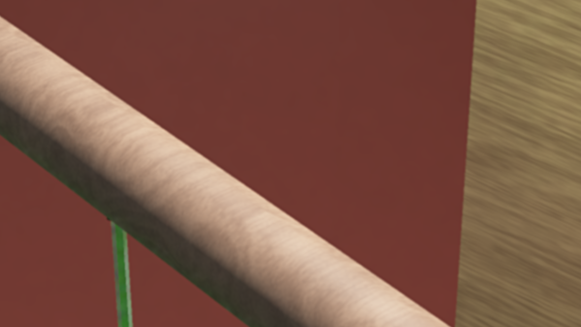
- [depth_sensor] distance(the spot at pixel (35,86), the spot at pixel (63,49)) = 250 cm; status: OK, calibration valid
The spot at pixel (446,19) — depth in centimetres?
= 294.3
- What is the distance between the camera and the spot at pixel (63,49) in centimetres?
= 286.5
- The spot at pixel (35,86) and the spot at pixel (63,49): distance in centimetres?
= 250
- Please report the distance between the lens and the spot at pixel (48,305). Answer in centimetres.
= 231.1
